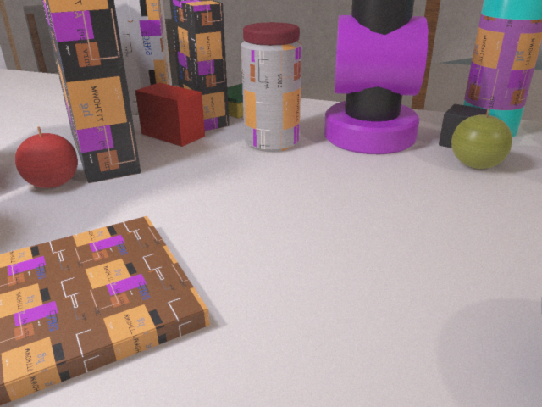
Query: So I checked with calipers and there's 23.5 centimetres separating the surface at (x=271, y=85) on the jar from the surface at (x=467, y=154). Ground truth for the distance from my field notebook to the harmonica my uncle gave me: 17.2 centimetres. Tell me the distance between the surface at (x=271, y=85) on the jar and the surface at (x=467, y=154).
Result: 23.5 centimetres
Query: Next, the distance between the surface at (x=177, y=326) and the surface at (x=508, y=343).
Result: Approximately 22.4 centimetres
